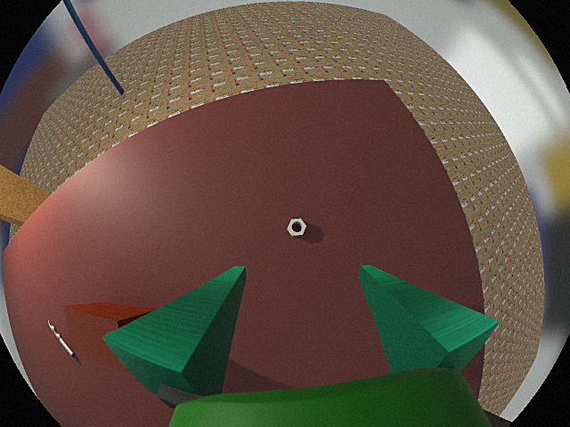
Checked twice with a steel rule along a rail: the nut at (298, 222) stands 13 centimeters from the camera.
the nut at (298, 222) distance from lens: 13 centimeters
